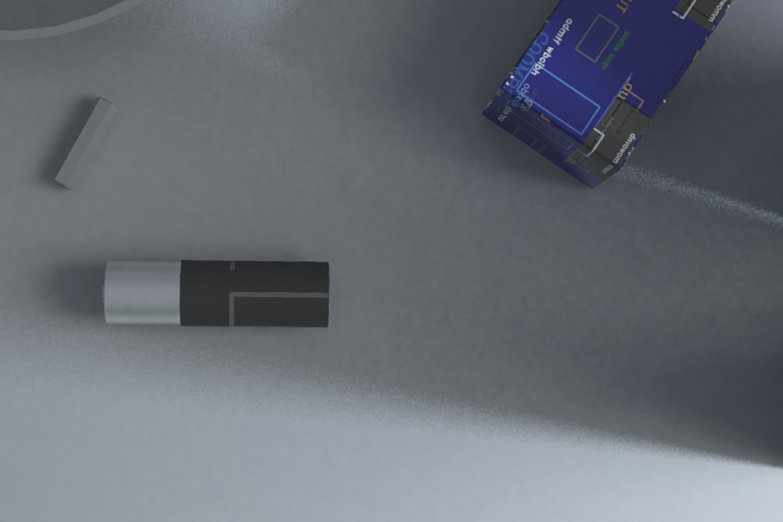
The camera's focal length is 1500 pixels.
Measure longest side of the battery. 2.8 in
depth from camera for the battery 18.2 in
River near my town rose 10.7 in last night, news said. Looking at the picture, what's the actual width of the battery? 0.8 in
